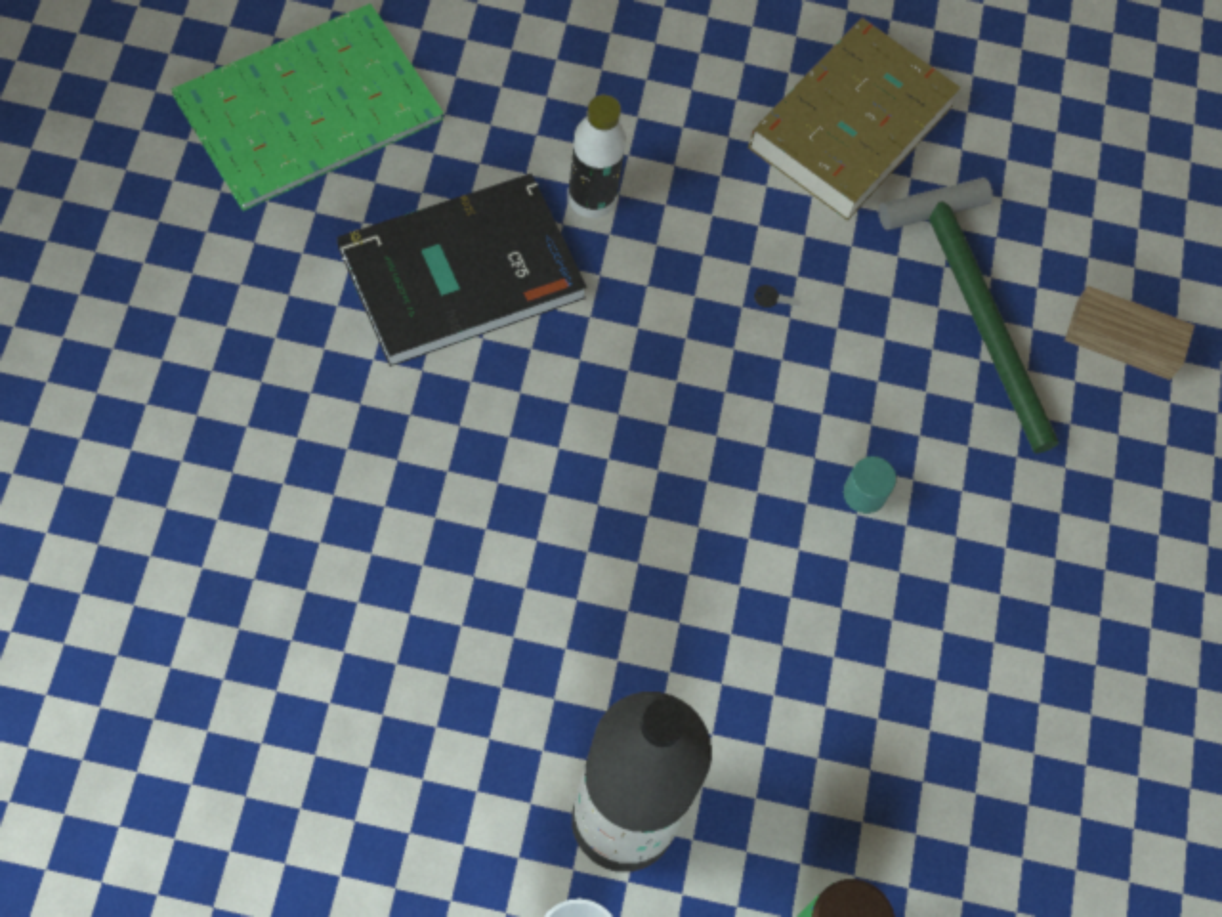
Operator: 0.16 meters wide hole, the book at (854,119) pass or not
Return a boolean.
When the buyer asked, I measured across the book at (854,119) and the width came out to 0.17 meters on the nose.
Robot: False
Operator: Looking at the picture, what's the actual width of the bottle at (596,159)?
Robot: 0.06 meters wide.
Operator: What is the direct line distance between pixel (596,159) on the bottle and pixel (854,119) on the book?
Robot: 0.38 meters
